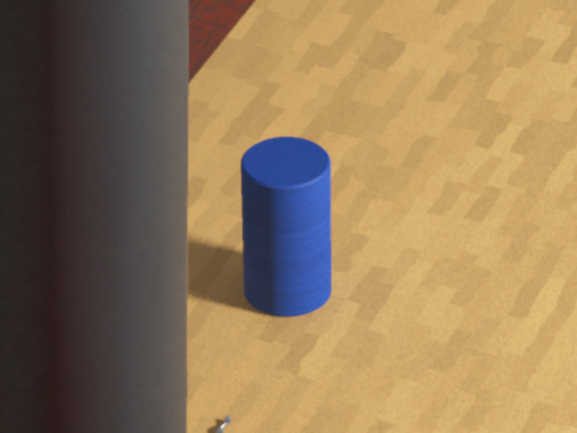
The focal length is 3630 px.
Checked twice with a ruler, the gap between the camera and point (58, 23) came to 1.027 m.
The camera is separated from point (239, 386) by 1.464 m.
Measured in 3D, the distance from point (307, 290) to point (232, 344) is 0.039 m.
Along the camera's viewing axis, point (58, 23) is 1.027 m out.
